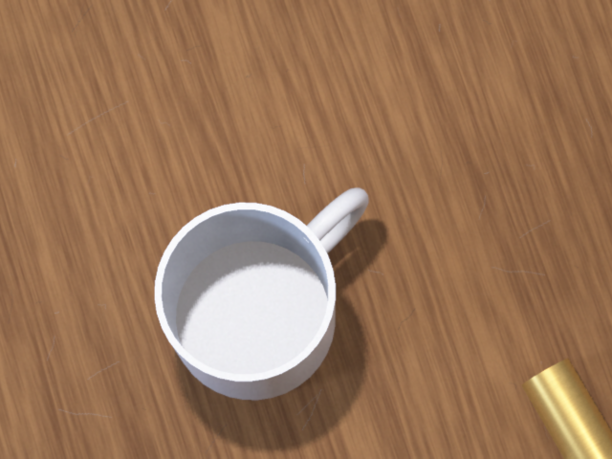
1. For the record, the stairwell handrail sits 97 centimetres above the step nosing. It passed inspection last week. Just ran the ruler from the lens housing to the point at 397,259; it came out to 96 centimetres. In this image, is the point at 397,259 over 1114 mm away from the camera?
no
